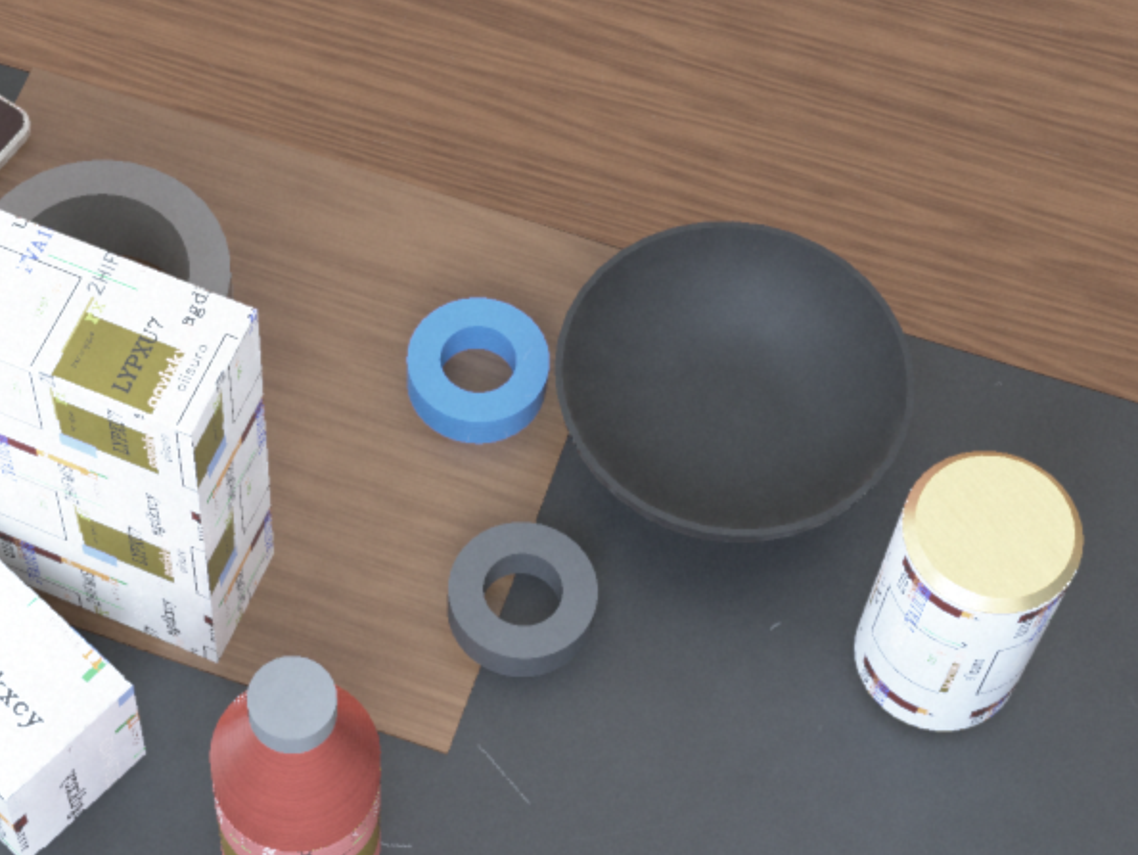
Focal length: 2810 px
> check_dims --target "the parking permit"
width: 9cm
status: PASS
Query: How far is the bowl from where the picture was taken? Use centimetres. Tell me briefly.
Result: Roughly 118.5cm from the viewpoint.
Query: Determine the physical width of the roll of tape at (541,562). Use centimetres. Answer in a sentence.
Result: My estimate is 5.9cm.
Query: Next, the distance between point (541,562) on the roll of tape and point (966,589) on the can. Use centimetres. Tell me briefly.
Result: About 19cm, straight-line.
